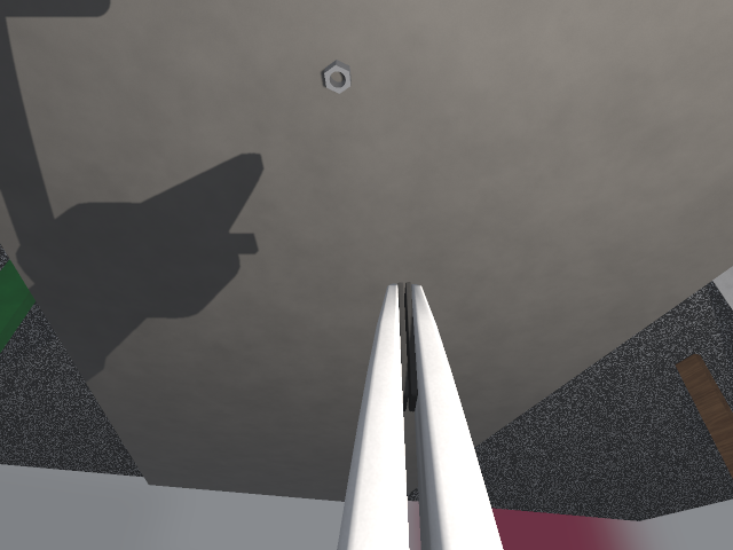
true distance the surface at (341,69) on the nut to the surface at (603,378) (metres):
2.337
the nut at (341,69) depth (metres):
0.312
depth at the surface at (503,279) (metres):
0.509
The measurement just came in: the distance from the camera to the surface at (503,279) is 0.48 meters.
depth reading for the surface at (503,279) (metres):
0.48
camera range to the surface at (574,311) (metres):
0.524
